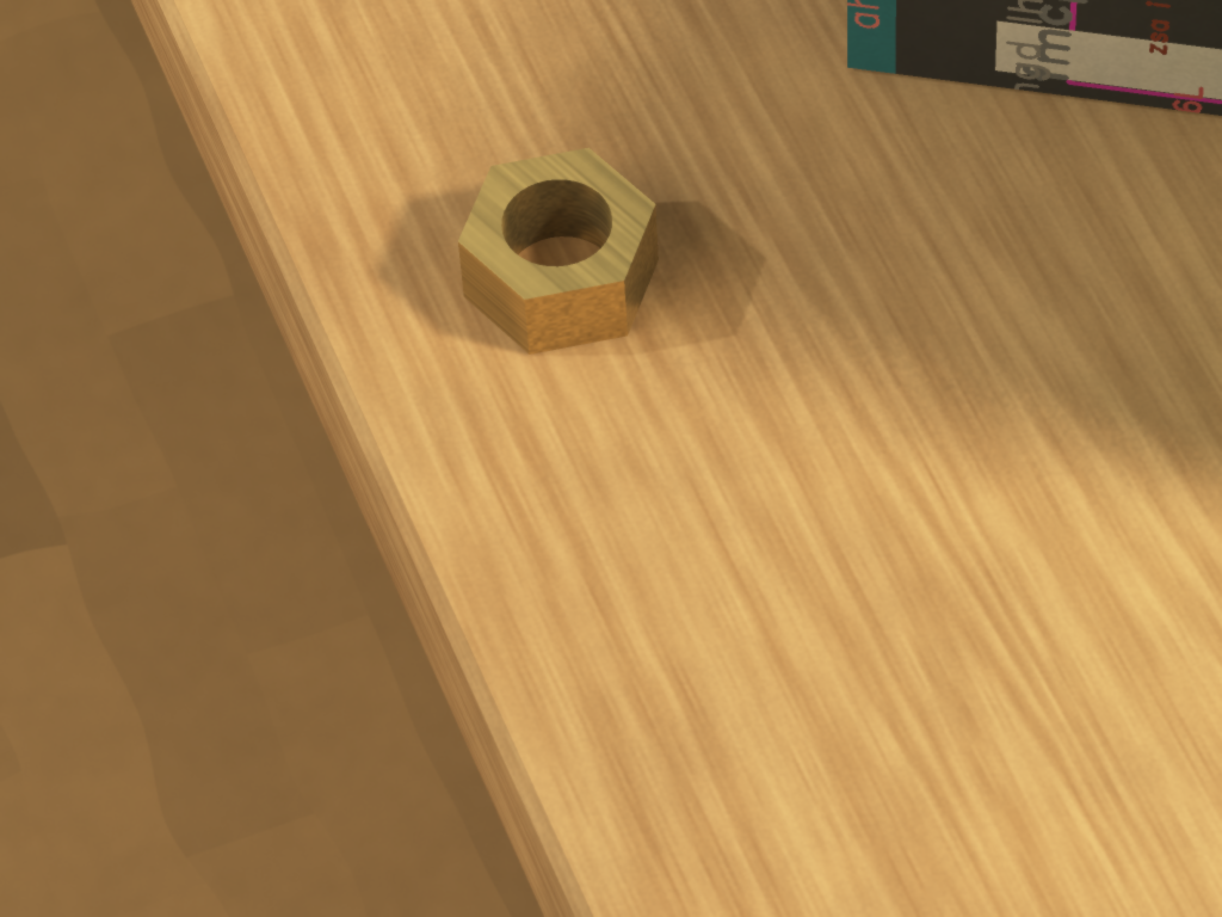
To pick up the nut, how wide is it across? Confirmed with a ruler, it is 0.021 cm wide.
That 0.021 cm doesn't fit this picture. I'd estimate 2.9 cm.
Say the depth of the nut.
73 cm
